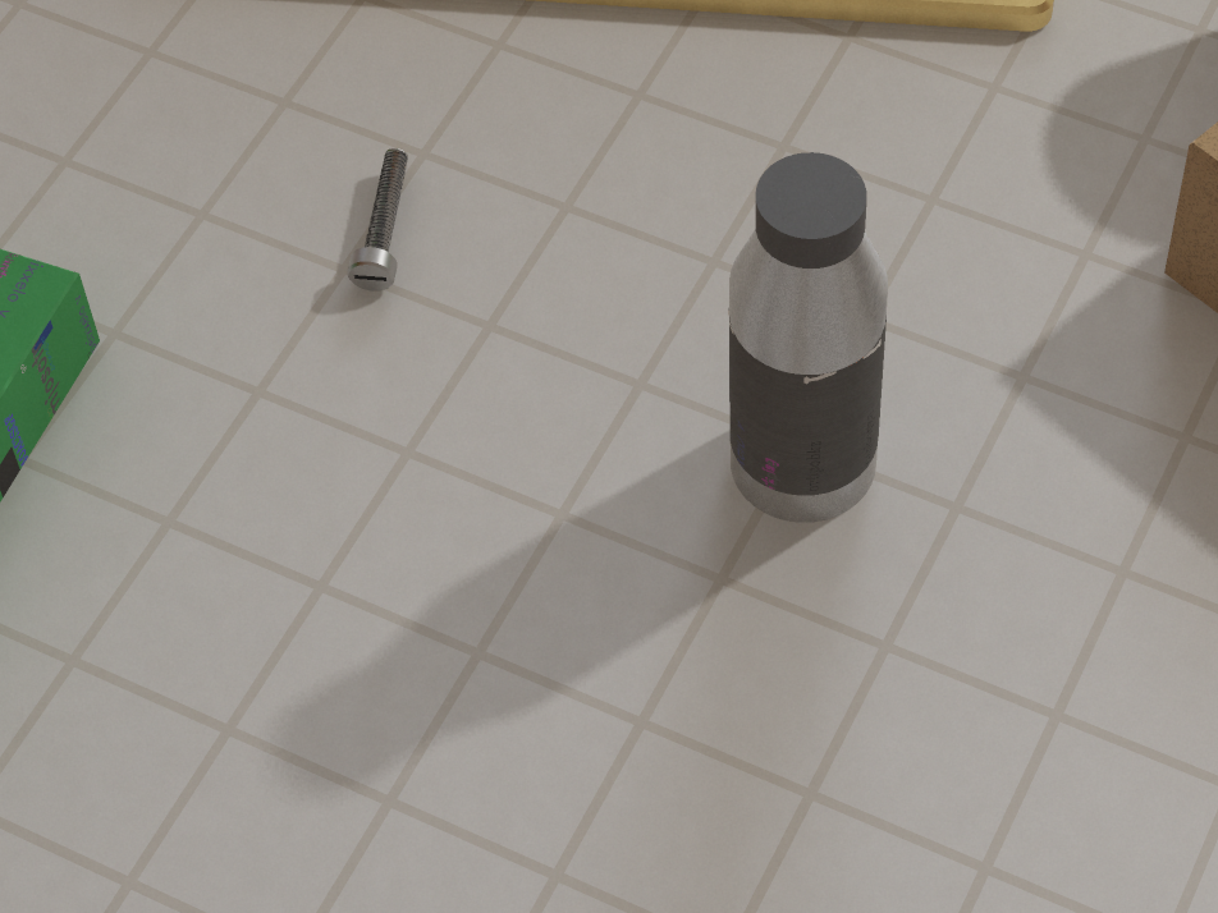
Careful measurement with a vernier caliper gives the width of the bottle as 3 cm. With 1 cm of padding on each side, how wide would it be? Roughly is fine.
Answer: 5 cm
